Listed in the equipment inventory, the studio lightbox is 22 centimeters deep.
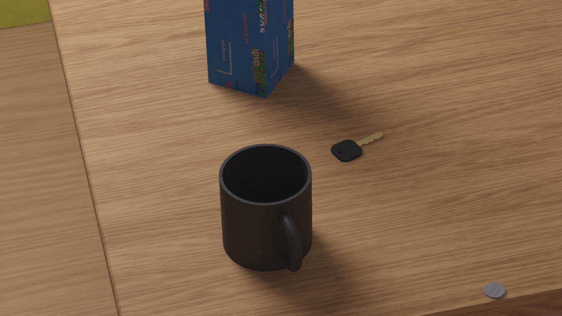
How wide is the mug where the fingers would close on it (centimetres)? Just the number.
8
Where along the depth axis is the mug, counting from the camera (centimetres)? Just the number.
134
